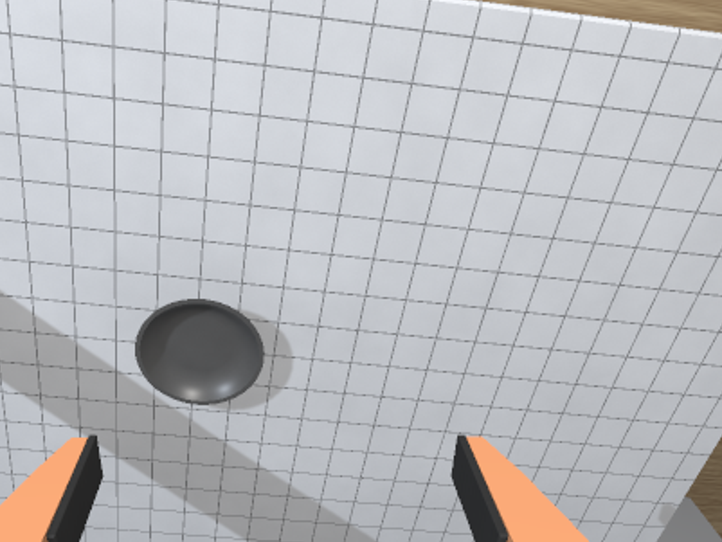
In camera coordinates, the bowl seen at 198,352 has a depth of 360 mm.
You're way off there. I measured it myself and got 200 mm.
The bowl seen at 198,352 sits 200 mm from the camera.
